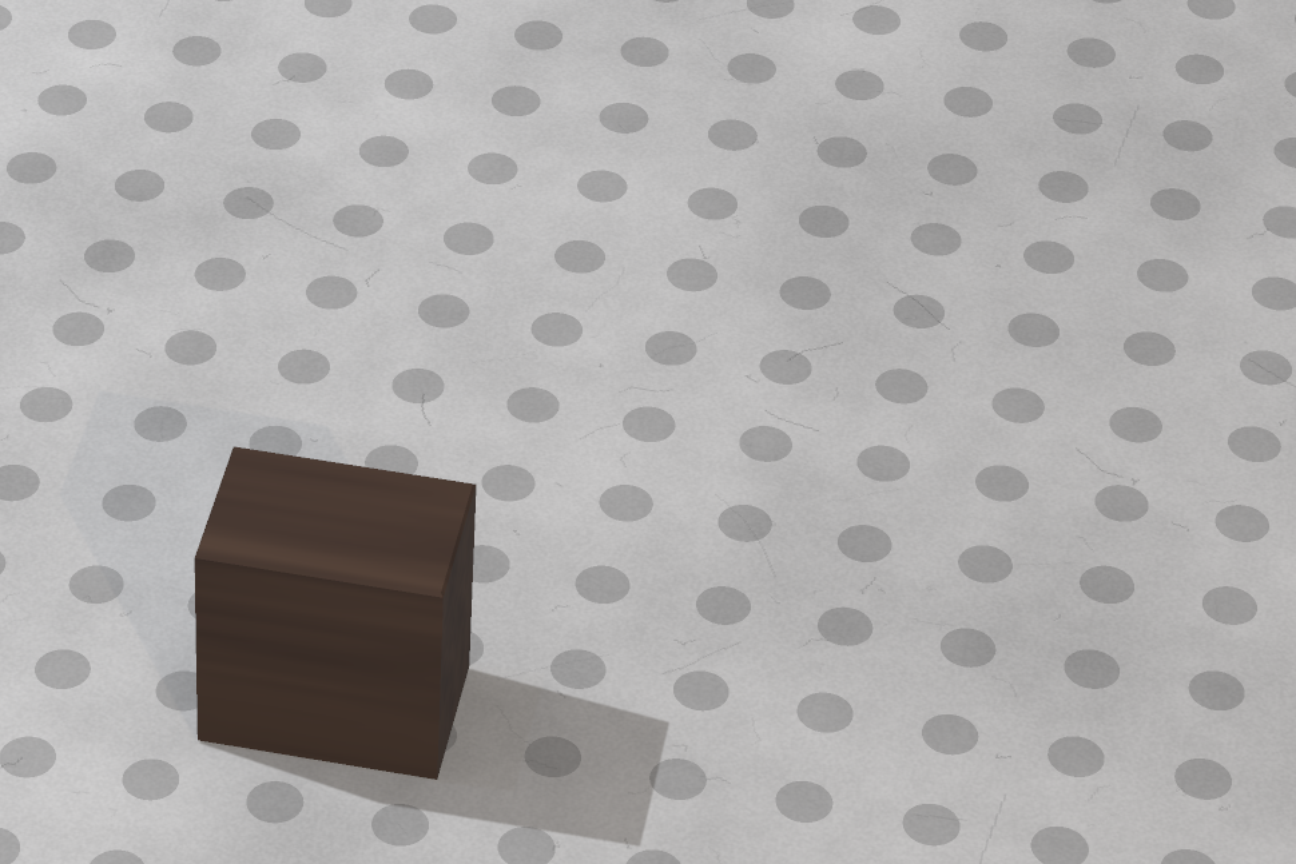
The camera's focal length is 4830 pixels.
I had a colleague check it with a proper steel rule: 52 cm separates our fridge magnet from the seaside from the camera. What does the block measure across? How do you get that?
Depth ≈ 81.0 cm
Endpoints: (195, 591), (470, 634)
Span in the image = √((470 − 195)² + (634 − 591)²) = 278 px
Physical span = depth × span in the image ÷ focal length = 81.0 × 278 ÷ 4830 = 4.7 cm
